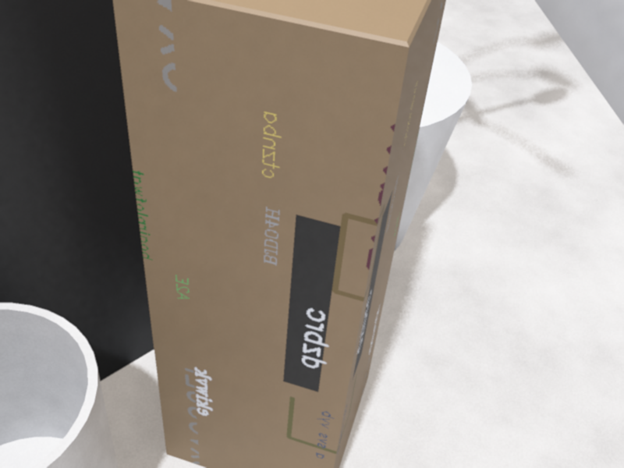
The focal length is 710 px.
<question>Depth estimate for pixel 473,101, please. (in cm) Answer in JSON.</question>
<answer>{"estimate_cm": 54.8}</answer>
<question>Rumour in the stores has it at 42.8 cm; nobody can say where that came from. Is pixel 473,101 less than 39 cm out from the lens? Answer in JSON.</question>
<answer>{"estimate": false}</answer>
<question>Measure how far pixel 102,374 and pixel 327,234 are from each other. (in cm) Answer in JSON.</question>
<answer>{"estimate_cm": 18}</answer>
